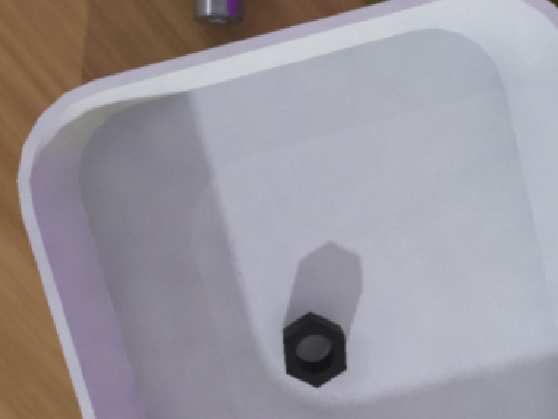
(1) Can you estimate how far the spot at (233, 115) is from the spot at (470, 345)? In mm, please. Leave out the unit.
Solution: 145
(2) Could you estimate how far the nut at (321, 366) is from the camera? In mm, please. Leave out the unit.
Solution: 251
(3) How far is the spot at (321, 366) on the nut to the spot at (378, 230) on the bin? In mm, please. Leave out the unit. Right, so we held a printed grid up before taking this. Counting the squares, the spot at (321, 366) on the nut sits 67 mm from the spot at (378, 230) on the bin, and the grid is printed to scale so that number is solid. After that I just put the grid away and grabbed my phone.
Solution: 67
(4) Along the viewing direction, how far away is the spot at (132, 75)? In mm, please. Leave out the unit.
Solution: 200
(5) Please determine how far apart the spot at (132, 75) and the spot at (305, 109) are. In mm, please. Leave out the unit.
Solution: 87
